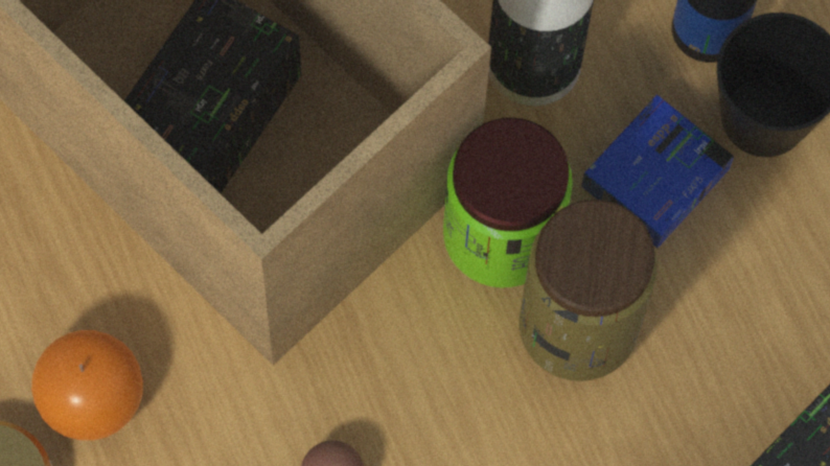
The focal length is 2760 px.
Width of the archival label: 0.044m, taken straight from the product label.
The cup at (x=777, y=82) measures 0.1m across.
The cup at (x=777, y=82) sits 1.95m from the camera.
